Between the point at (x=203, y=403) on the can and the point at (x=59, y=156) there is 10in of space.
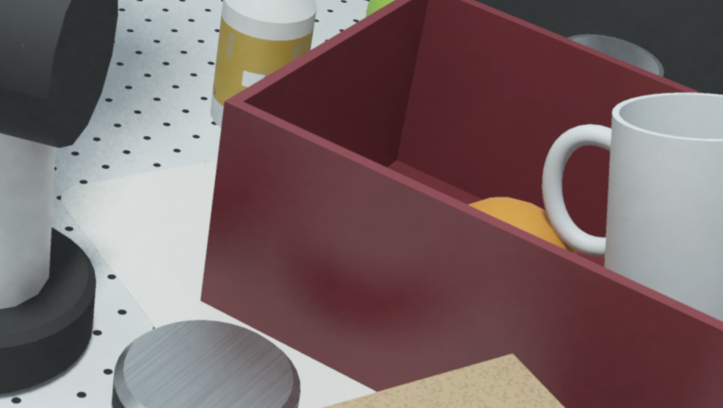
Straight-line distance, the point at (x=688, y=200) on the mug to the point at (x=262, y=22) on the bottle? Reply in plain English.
Straight-line distance, the point at (x=688, y=200) on the mug to the point at (x=262, y=22) on the bottle: 12in.
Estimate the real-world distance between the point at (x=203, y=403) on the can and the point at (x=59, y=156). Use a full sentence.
The distance from the point at (x=203, y=403) on the can to the point at (x=59, y=156) is 10in.
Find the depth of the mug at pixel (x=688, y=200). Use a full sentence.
Along the camera's viewing axis, the mug at pixel (x=688, y=200) is 25.8in out.
